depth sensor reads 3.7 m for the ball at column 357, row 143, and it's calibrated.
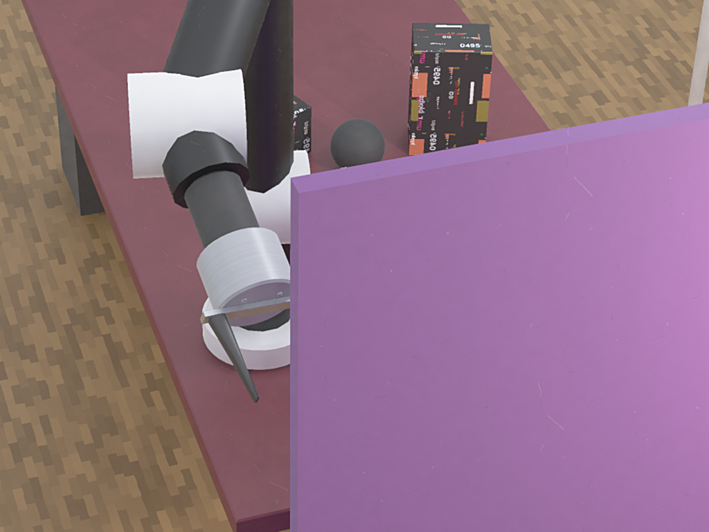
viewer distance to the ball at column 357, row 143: 3.7 m
